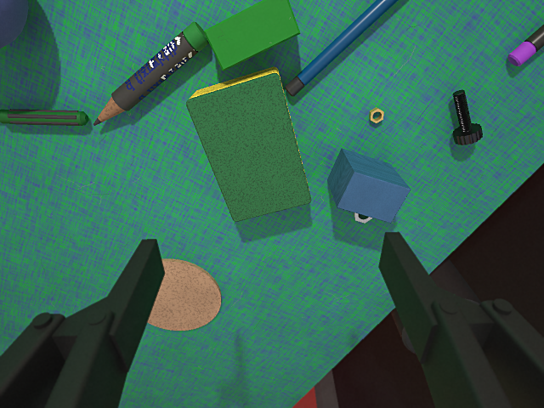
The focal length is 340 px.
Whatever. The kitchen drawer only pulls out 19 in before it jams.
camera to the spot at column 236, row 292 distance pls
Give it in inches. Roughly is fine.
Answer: Approx. 14 in
